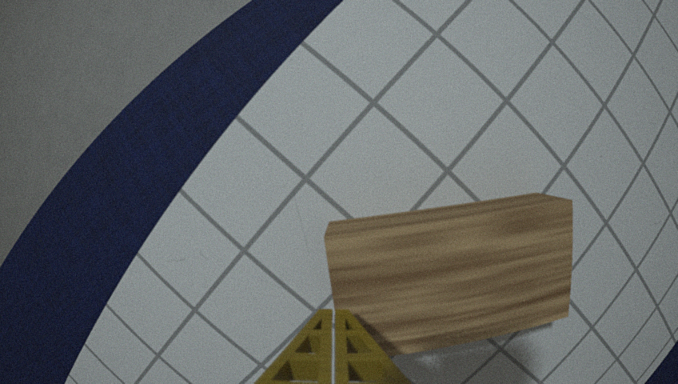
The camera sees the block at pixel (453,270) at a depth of 124 millimeters.
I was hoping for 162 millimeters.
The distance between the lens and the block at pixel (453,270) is 124 millimeters.
